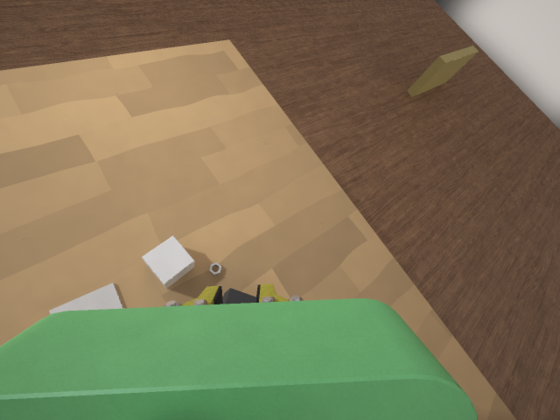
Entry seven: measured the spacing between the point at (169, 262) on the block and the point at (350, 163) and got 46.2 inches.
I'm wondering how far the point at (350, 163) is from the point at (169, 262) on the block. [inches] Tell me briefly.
No need to estimate: it's 46.2 inches.

